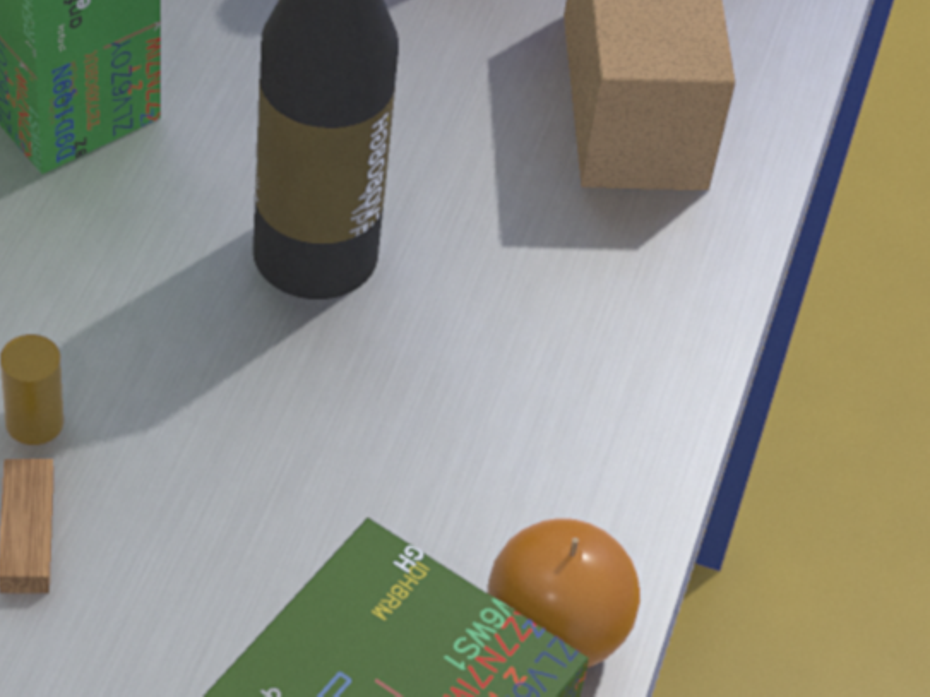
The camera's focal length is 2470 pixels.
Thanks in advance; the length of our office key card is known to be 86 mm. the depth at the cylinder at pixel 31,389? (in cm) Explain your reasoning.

Physical size ≈ 5.1 cm
Edges: (29, 334), (34, 444)
Size in pixels = √((34 − 29)² + (444 − 334)²) = 110 px
Distance = focal length × physical size ÷ size in pixels = 2470 × 5.1 ÷ 110 = 114.5 cm
